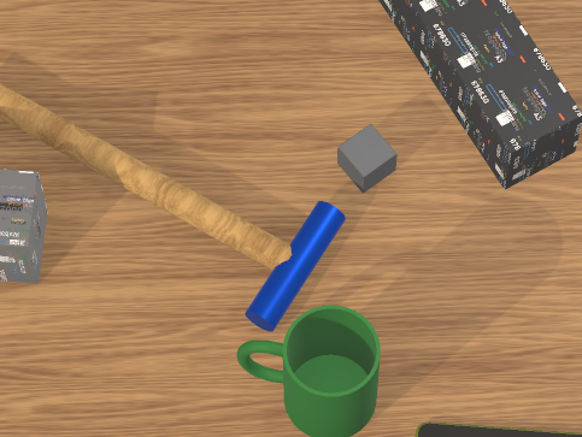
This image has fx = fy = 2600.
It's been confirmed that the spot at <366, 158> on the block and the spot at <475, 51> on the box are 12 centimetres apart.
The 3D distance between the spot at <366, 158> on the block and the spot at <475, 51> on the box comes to 12 centimetres.
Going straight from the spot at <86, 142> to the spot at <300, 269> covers 20 centimetres.
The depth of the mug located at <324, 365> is 202 centimetres.
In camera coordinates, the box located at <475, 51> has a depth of 205 centimetres.
